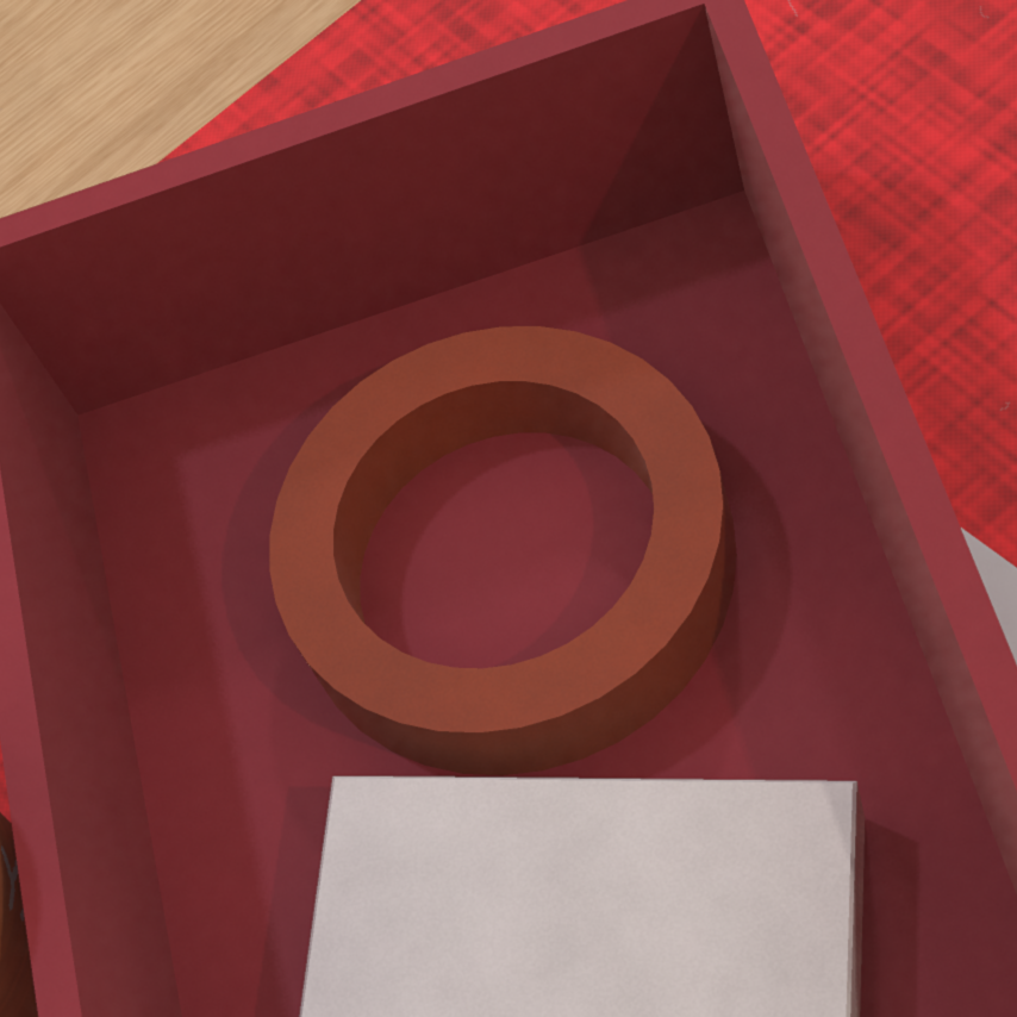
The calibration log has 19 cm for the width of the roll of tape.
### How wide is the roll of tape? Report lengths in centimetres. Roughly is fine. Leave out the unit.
19

